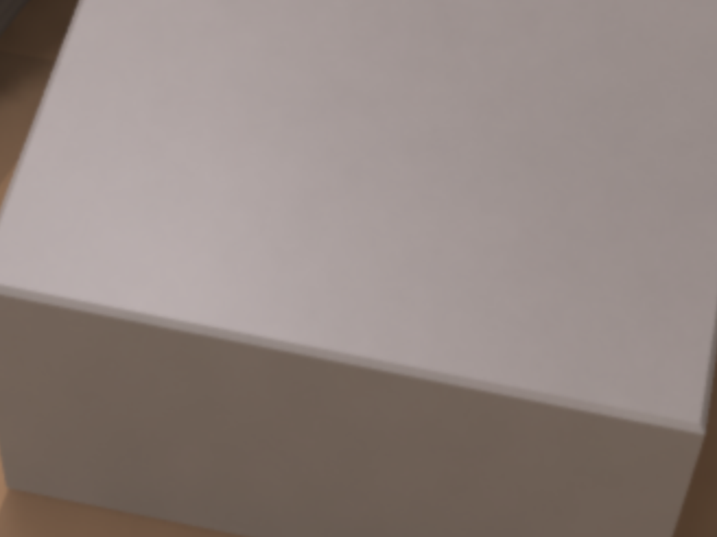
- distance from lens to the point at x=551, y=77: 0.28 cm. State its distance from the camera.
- About 0.285 m, going by the photo. Is 0.28 cm a typo?
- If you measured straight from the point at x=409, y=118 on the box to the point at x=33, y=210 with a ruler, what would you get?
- Somewhere around 0.047 m.
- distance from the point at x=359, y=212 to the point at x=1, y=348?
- Just about 0.045 m.
